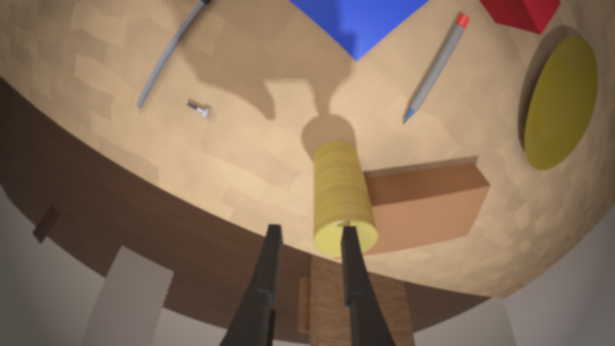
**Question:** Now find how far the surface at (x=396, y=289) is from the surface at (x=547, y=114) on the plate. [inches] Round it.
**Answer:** Approx. 64 inches

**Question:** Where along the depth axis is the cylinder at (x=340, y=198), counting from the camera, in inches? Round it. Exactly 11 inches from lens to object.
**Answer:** 11 inches

